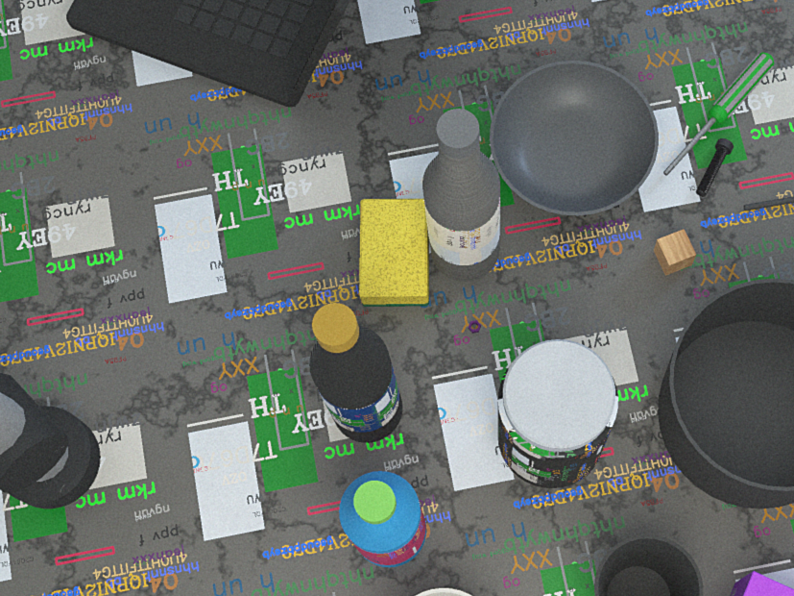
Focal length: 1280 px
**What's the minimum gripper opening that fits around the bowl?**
0.145 metres

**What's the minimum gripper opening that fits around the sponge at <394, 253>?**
0.058 metres

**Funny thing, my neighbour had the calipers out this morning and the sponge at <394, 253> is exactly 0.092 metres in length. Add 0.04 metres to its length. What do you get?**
0.132 metres

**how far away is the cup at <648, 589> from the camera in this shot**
1.036 metres

